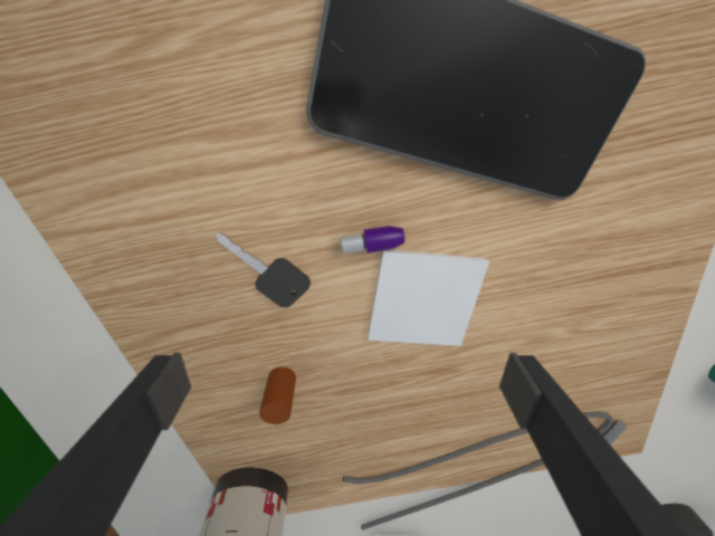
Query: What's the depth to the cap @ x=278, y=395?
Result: approximately 19.7cm
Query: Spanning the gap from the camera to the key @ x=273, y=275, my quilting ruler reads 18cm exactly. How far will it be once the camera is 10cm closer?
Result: 8cm
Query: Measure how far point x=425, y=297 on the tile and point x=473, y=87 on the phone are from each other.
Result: approximately 11cm
